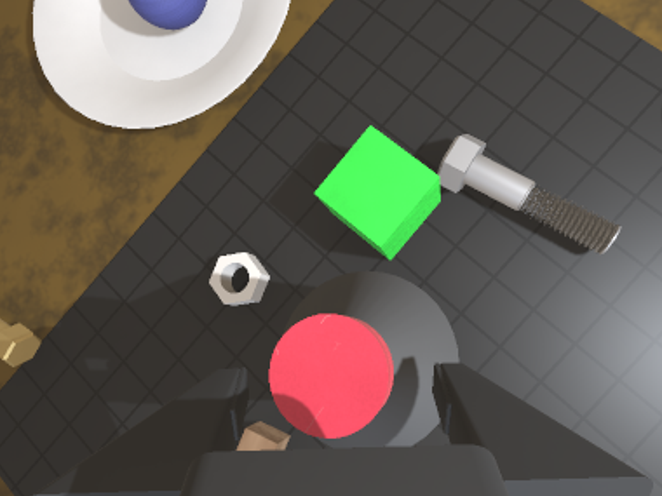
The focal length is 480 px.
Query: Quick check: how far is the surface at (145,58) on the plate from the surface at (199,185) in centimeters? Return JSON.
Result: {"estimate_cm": 11.2}
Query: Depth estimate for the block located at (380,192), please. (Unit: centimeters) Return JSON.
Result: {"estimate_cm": 27.1}
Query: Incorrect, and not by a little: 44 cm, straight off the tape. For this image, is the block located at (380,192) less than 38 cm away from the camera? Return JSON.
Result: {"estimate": false}
